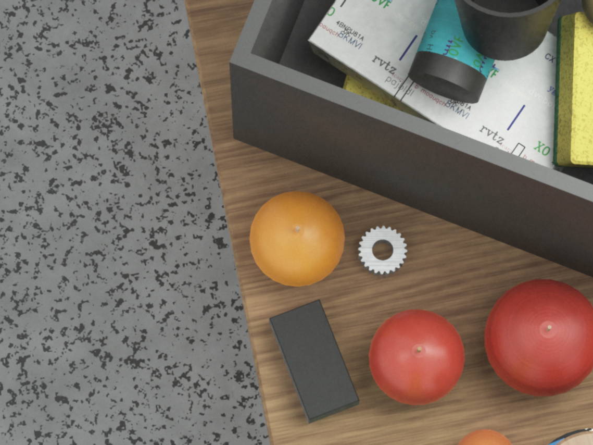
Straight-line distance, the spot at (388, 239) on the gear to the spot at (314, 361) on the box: 0.1m.
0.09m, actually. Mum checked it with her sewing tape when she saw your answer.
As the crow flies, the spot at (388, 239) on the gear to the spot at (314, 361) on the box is 0.09m.
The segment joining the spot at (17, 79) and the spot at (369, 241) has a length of 0.92m.
